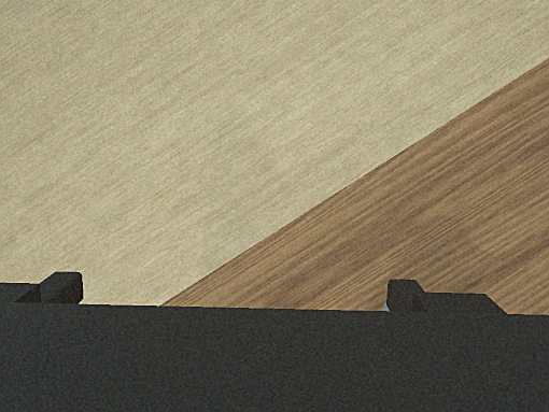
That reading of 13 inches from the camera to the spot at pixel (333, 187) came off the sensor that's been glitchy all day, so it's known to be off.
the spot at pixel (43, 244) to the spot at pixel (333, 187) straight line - 37.2 inches
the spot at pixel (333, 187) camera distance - 49.3 inches
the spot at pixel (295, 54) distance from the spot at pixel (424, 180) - 50.1 inches
